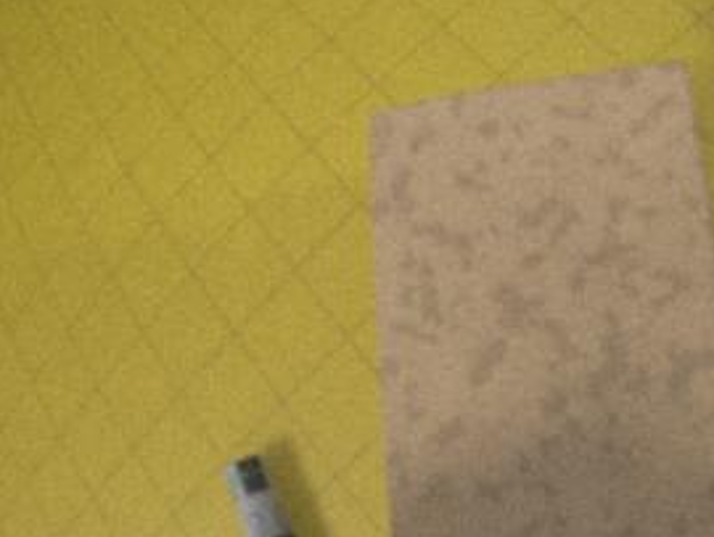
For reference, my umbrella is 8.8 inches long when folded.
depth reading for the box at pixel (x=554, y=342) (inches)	3.8
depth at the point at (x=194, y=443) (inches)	9.1
